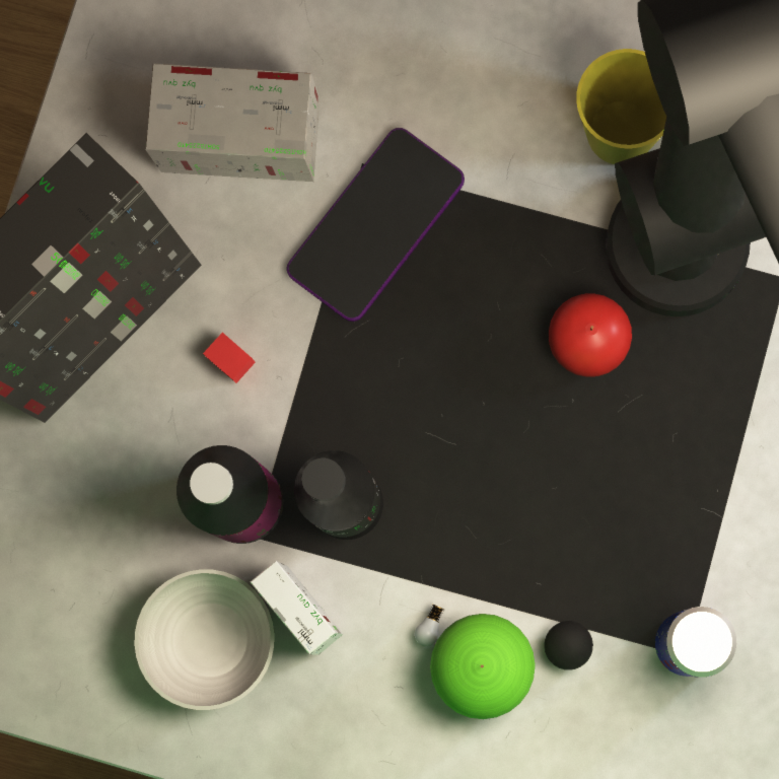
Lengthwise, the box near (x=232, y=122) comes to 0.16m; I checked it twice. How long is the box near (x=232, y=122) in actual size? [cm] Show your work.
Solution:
Actual size ≈ 16.0 cm, as given
There's nothing to calculate: the length is 16.0 cm.
